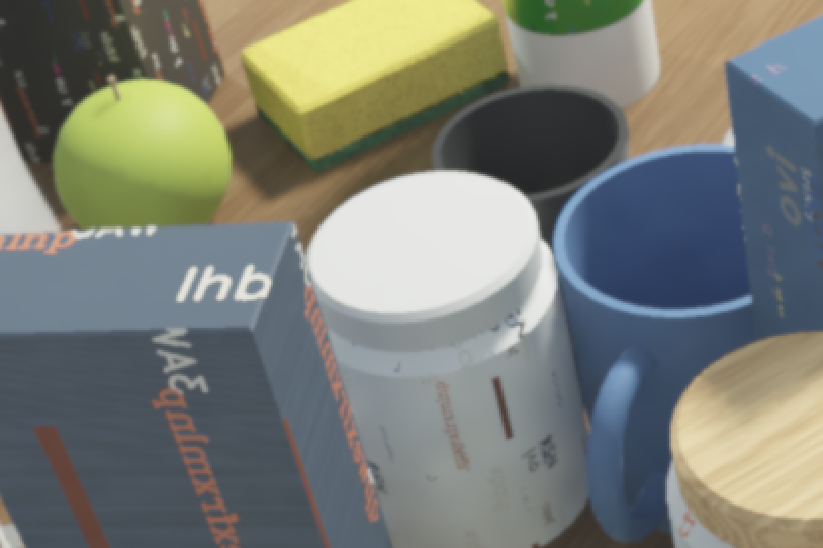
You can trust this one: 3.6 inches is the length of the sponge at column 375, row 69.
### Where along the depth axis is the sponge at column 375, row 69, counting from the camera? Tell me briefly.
It's 25.4 inches away.

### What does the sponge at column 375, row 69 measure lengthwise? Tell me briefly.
3.6 inches.

